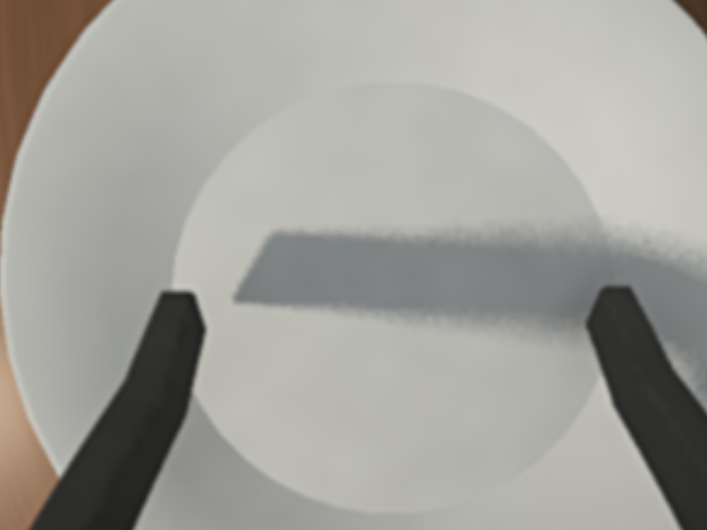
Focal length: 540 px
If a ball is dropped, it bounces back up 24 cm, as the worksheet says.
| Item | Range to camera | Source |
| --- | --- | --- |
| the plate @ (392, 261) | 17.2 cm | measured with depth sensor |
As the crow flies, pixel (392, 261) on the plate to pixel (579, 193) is 6.6 cm.
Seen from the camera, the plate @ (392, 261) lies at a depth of 17.2 cm.
